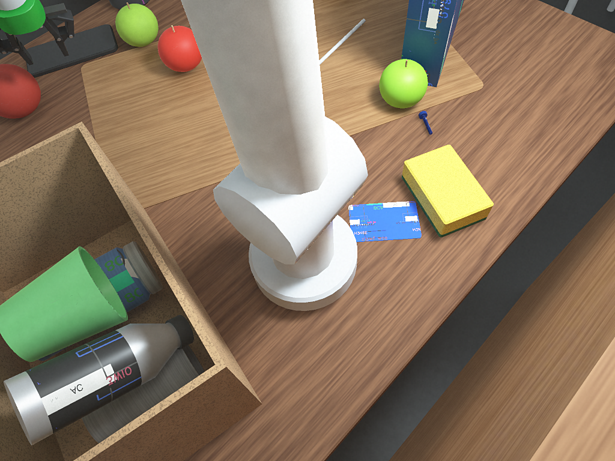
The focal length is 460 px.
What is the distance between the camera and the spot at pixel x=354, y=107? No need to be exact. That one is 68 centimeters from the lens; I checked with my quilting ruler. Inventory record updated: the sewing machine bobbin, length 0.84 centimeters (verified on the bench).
68 centimeters
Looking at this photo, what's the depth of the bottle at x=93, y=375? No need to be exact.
about 37 centimeters
